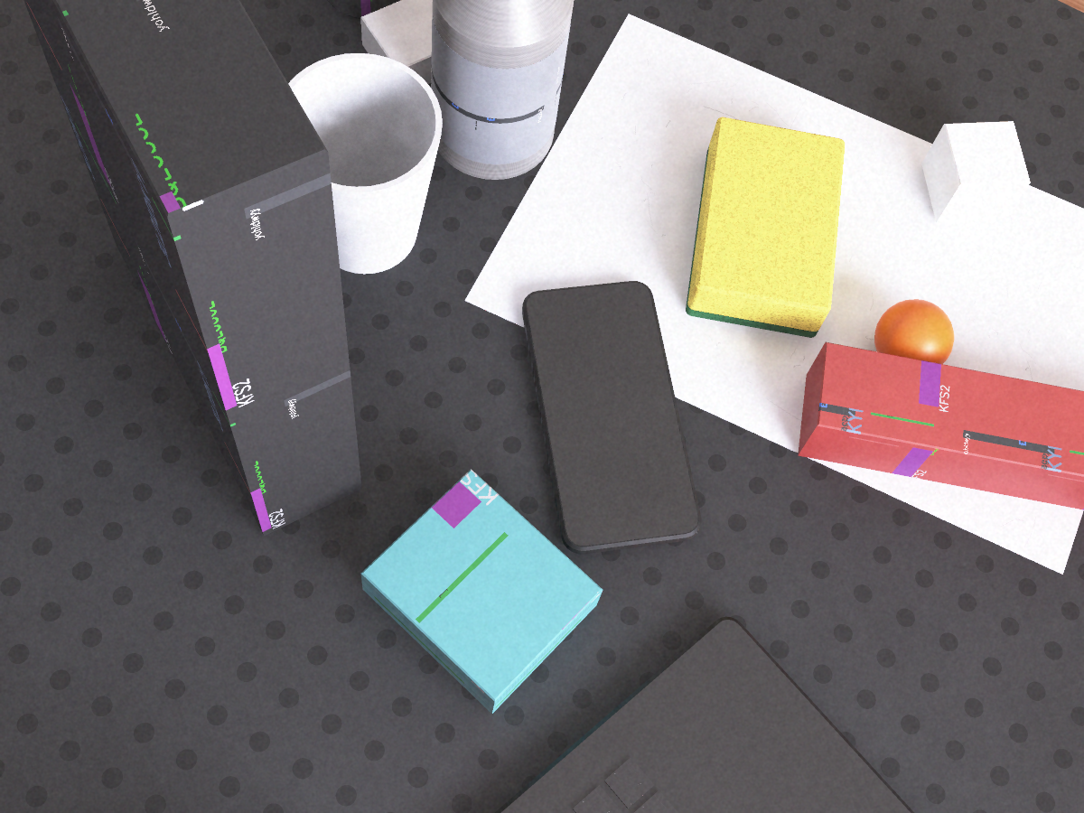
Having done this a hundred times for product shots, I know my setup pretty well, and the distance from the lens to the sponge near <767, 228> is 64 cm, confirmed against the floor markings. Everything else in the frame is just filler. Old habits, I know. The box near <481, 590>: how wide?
7.5 cm
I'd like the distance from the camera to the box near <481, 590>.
56.5 cm
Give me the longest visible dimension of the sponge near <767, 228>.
9.6 cm
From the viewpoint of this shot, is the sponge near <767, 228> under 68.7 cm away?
Yes
